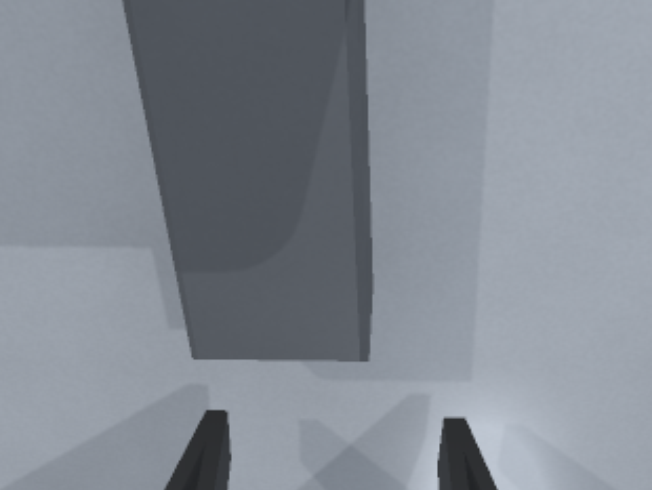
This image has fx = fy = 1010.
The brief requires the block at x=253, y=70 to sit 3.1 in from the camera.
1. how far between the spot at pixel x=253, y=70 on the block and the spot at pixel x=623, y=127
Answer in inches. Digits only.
1.8
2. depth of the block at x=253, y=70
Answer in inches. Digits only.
3.9
